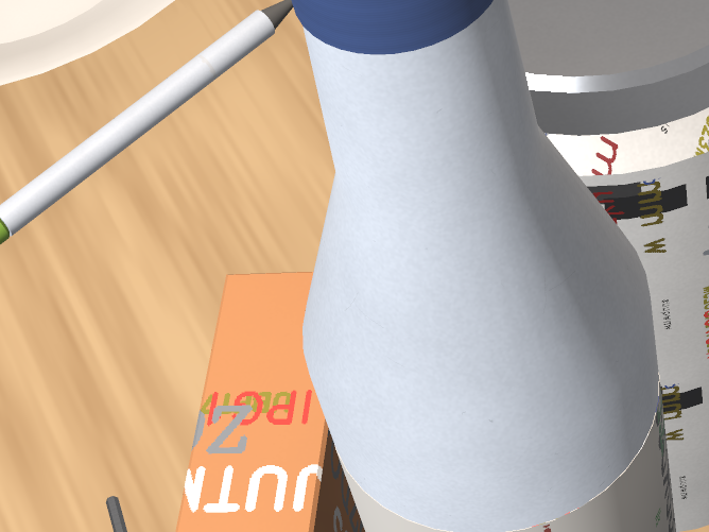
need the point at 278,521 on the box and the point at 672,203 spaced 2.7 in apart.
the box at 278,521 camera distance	14.4 in
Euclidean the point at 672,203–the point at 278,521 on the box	4 in
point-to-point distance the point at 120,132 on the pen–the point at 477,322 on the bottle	11.2 in
